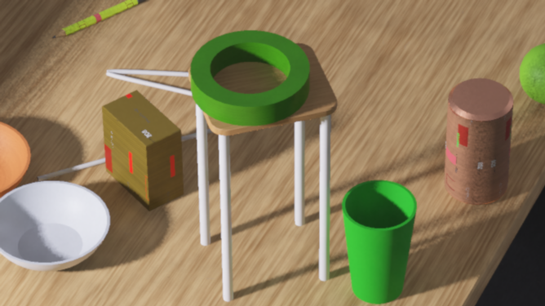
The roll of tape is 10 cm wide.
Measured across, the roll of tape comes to 10 cm.
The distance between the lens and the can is 256 cm.
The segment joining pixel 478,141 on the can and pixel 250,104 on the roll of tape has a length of 28 cm.
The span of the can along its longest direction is 12 cm.
